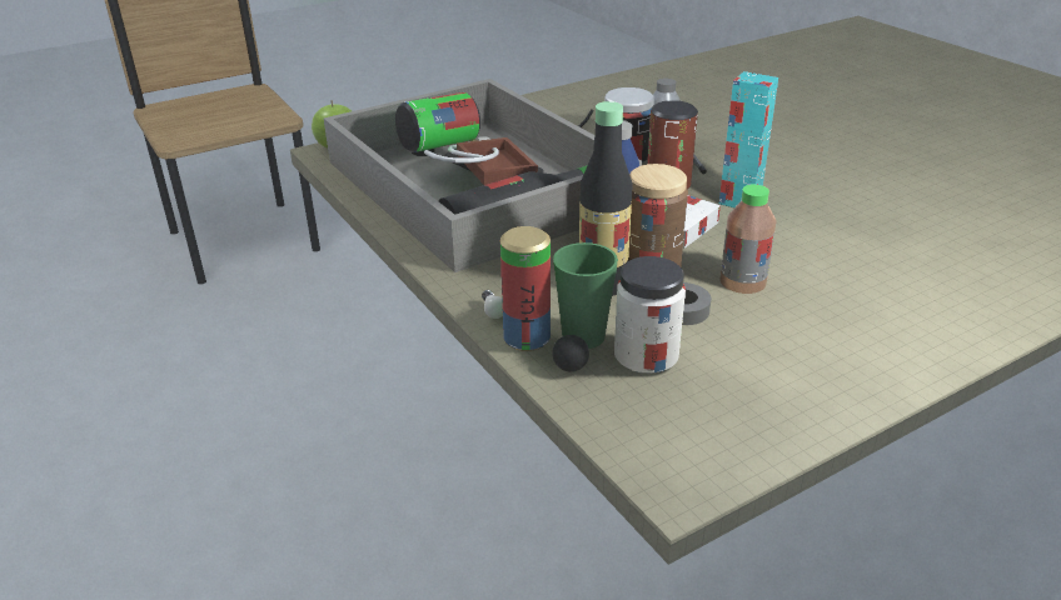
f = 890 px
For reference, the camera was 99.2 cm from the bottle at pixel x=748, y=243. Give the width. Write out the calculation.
Distance from the camera ≈ 99.2 cm (your figure)
Edge pixels: (726, 236), (772, 242)
Span in the image = √((772 - 726)² + (242 - 236)²) = 46 px
Physical span = distance from the camera · span in the image / focal length = 99.2 · 46 / 890 = 5.1 cm
